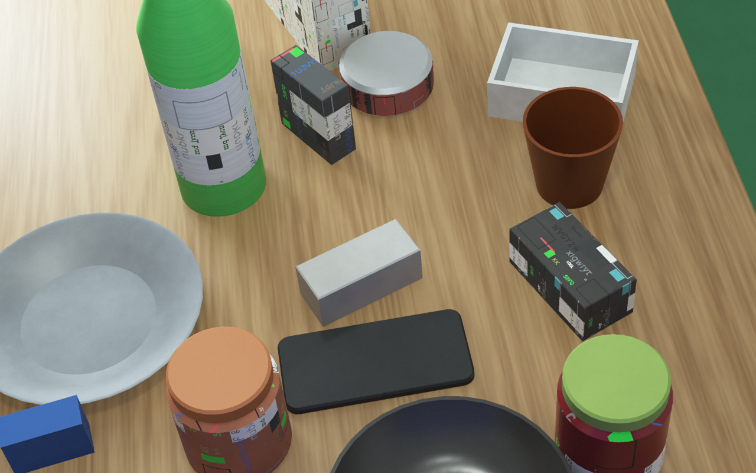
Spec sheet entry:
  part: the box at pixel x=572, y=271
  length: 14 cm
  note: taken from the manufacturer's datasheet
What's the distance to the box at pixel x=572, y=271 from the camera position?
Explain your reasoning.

True span = 14.0 cm (from the question)
Edge pixels: (526, 219), (618, 320)
Span in pixels = √((618 - 526)² + (320 - 219)²) = 137 px
Focal length ≈ 1350 px
Distance from the camera = focal length × true span / span in pixels = 1350 × 14.0 / 137 = 138.0 cm
